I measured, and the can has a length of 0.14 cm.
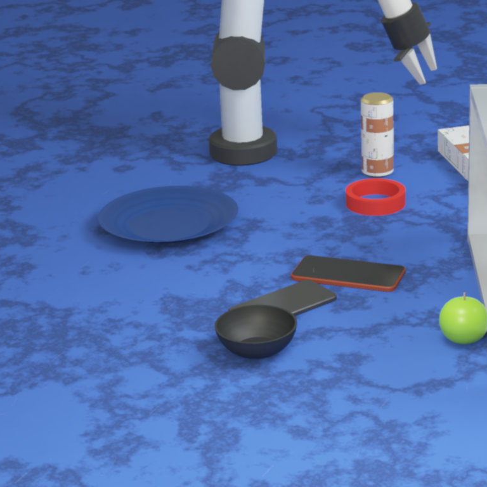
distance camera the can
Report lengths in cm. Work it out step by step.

0.14 cm can't be right, so I'll go by the picture.
Real size ≈ 14.1 cm
Endpoints: (376, 92), (377, 177)
Apparent size = sqrt((377 - 376)^2 + (177 - 92)^2) = 85 px
Focal length ≈ 1460 px
Depth = focal length * real size / apparent size = 1460 * 14.1 / 85 = 242.2 cm
